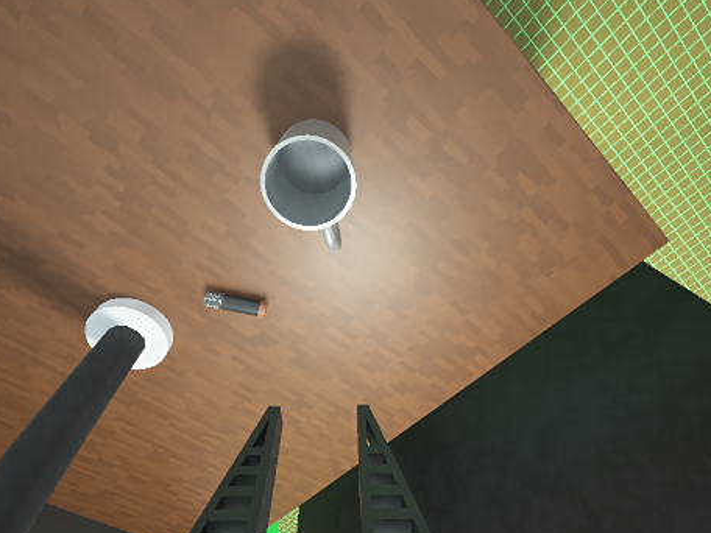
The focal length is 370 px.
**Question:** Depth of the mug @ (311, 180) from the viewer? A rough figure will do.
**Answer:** approximately 35 centimeters

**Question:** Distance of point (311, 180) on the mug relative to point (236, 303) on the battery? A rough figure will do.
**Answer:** approximately 16 centimeters

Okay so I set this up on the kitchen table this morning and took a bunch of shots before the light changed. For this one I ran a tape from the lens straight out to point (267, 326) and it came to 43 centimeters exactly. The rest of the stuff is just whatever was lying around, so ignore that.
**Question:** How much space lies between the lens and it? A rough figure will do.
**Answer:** 43 centimeters

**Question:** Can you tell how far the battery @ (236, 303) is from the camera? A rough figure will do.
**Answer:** approximately 39 centimeters

